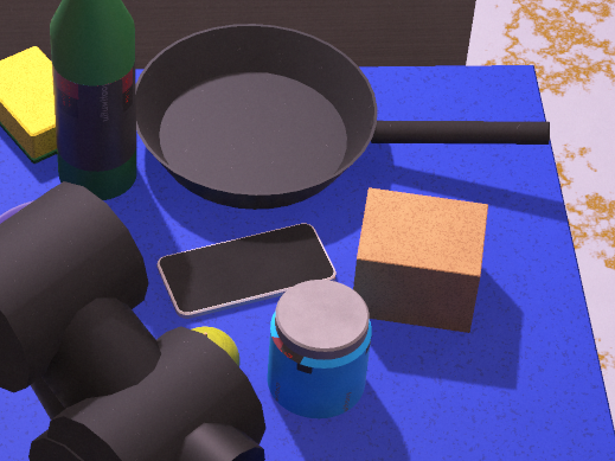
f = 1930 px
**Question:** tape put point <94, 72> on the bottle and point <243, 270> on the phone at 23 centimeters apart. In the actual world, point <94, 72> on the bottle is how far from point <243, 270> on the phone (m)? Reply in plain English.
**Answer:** The direct distance between point <94, 72> on the bottle and point <243, 270> on the phone works out to 0.23 metres.

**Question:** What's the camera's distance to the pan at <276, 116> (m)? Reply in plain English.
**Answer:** The distance between the lens and the pan at <276, 116> is 1.94 metres.

